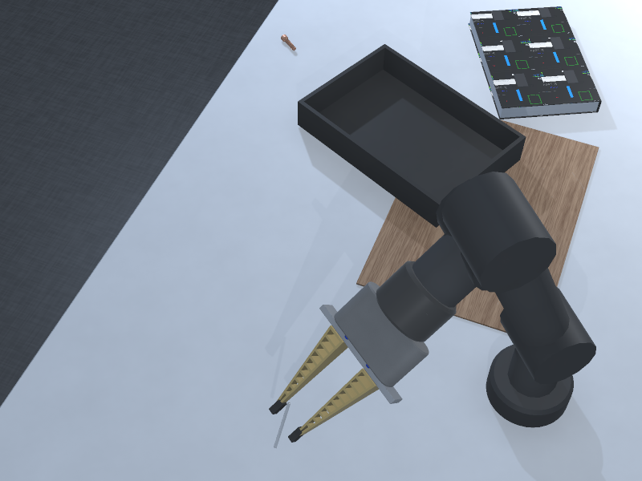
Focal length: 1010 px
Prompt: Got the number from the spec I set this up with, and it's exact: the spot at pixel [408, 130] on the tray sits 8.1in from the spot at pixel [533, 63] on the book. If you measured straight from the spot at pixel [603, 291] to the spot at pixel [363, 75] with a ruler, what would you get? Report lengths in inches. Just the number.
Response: 16.7

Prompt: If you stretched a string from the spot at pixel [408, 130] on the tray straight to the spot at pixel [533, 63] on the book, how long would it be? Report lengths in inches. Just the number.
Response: 8.1

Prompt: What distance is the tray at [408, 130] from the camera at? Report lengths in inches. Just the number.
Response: 50.6

